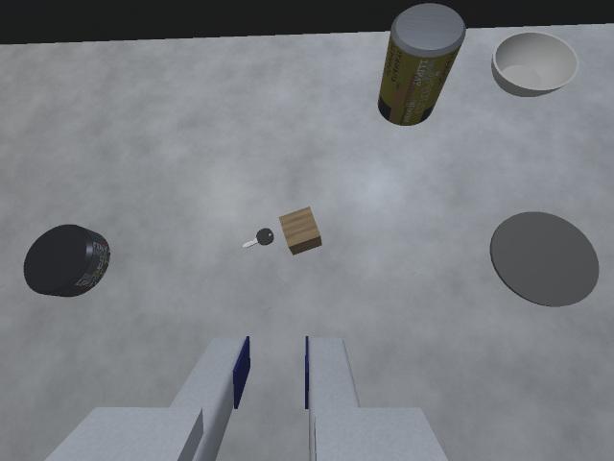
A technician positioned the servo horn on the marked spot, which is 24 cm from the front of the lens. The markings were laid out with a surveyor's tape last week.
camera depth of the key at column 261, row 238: 34 cm
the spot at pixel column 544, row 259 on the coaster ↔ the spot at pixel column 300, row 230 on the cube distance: 26 cm
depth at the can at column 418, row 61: 29 cm
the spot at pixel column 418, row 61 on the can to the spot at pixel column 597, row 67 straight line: 30 cm
